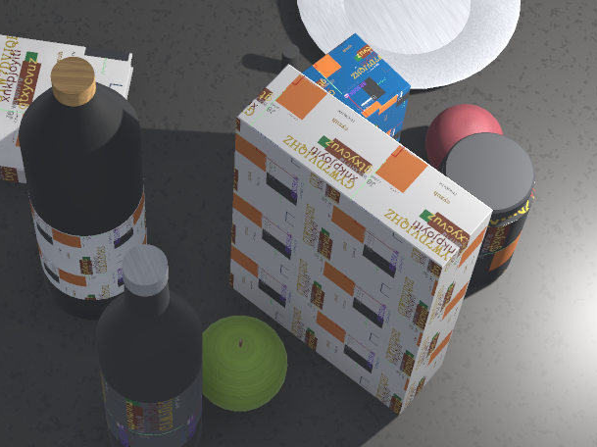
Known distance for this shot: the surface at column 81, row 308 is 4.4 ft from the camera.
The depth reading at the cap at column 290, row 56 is 4.7 ft.
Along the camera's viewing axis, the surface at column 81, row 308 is 4.4 ft out.
